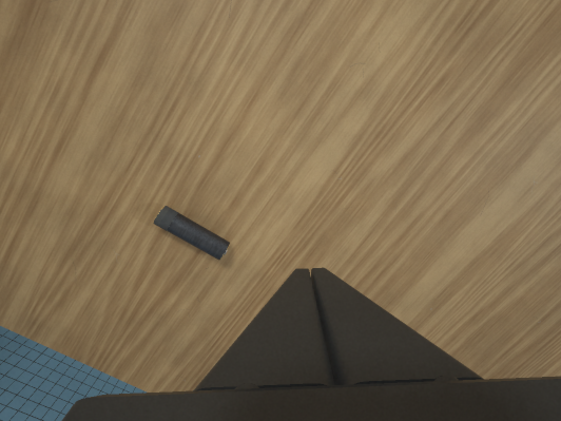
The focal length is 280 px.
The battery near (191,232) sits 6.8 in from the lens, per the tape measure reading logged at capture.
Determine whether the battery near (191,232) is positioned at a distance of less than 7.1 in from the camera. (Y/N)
Y
